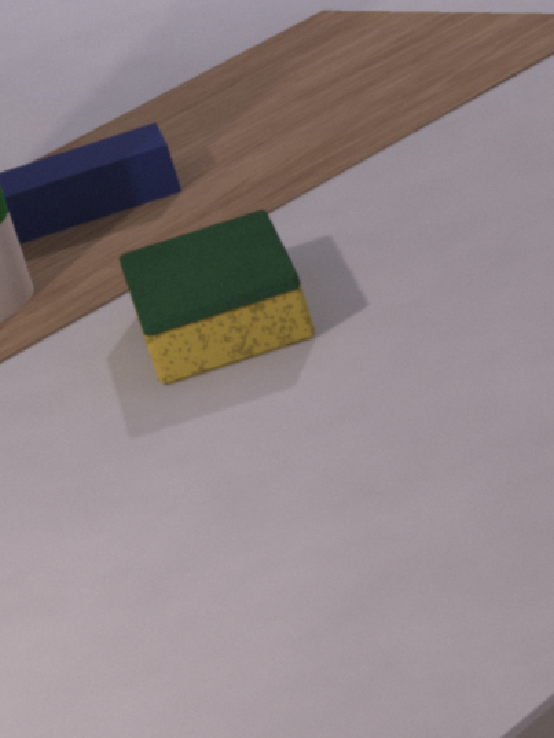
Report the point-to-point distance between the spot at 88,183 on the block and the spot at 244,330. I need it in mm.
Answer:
266 mm.
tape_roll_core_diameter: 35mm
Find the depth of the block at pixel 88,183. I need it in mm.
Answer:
1714 mm.
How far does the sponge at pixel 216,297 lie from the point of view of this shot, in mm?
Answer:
1469 mm.
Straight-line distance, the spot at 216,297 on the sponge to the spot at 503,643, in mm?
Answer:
352 mm.
